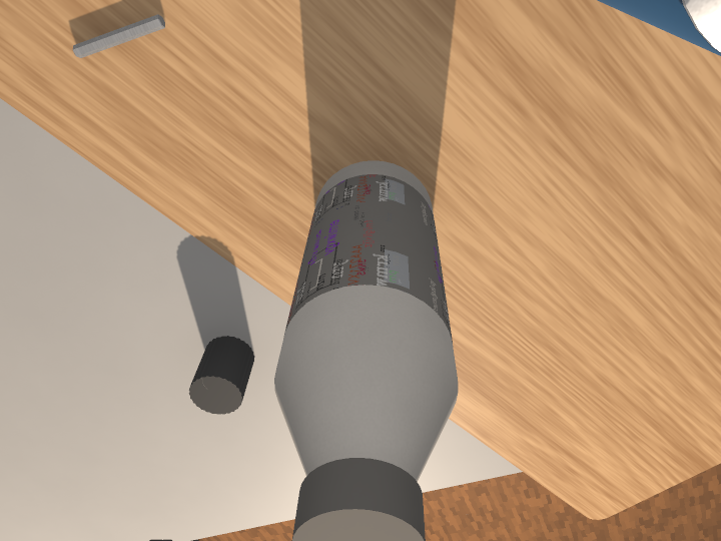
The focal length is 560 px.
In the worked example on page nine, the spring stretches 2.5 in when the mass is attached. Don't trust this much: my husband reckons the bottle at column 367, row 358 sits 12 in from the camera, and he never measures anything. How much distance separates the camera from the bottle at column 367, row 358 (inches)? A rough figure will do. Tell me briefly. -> The depth of the bottle at column 367, row 358 is 6 in.
